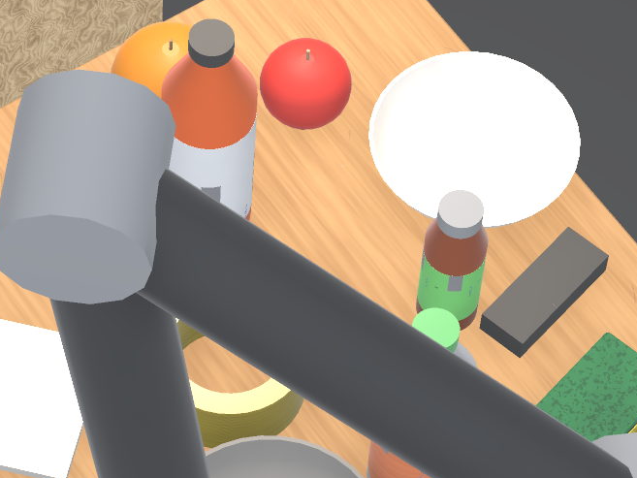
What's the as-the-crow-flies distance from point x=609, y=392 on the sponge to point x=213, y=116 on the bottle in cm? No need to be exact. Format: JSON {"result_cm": 32}
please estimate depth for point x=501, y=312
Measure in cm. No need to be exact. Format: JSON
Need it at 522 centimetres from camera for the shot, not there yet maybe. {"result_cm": 241}
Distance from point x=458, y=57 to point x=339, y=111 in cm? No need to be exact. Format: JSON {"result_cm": 9}
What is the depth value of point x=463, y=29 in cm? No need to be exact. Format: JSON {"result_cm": 339}
